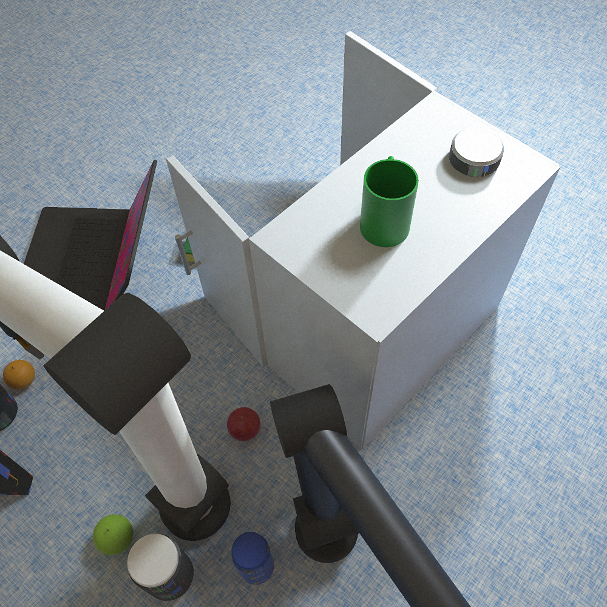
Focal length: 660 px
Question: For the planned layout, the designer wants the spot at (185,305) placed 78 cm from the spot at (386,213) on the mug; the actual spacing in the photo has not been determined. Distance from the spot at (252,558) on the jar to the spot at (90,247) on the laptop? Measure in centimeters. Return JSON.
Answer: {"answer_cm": 85.7}

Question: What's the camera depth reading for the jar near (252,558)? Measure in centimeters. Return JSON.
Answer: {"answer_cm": 107.2}

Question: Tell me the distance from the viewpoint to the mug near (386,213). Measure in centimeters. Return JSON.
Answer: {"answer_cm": 94.8}

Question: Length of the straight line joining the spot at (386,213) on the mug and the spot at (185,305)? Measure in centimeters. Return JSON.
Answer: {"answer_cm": 68.6}

